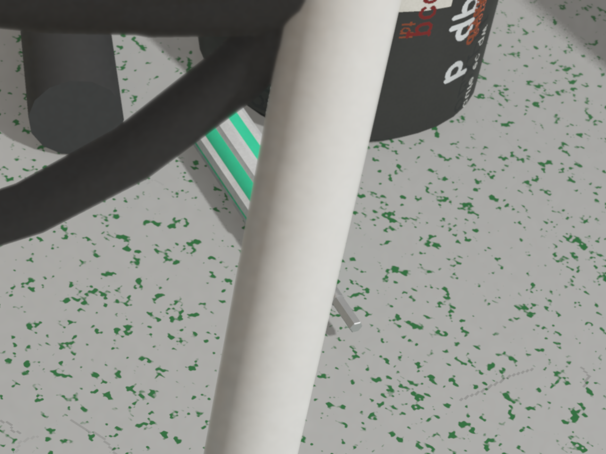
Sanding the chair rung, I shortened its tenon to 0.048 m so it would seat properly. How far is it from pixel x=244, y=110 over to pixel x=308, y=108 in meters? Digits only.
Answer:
0.319
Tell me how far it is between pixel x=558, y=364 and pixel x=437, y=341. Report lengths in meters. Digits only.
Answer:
0.031
